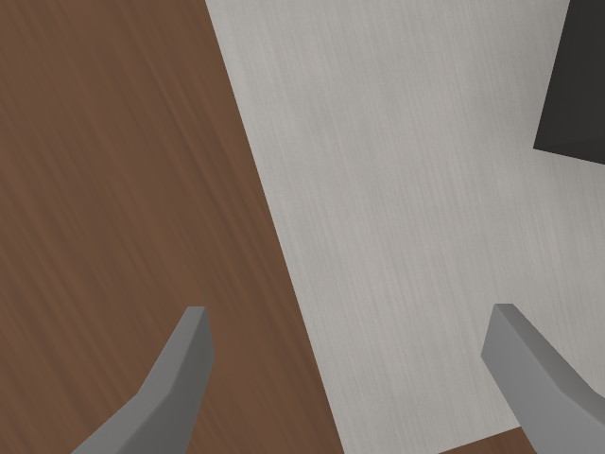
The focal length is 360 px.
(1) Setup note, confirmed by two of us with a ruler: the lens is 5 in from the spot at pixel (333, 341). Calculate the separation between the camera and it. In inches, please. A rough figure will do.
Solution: 5 in
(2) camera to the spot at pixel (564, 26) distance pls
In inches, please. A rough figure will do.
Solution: 5 in
